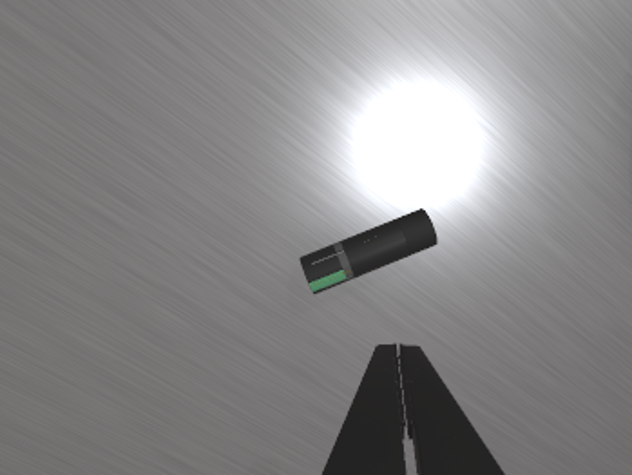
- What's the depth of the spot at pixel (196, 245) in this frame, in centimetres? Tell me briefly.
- Somewhere near 22.8 centimetres.
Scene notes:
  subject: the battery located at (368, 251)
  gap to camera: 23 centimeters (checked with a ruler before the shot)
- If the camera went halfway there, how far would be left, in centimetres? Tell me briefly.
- That comes to 11.5 centimetres.
